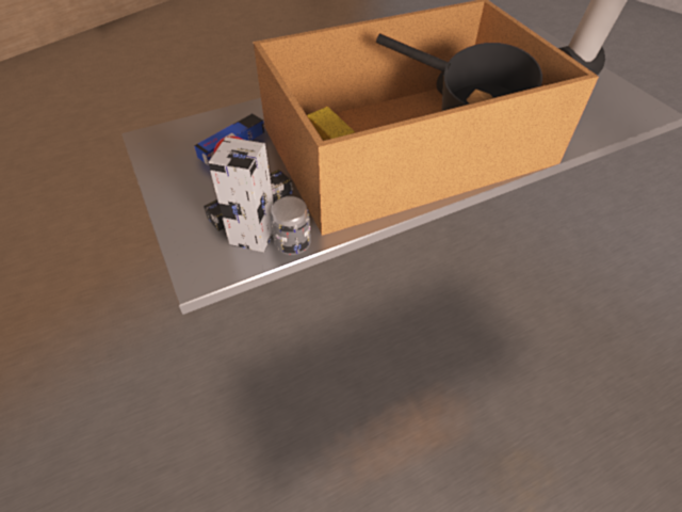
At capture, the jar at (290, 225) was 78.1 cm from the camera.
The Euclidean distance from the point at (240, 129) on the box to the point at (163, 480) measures 85.6 cm.
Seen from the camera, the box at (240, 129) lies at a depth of 102.2 cm.
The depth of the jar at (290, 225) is 78.1 cm.
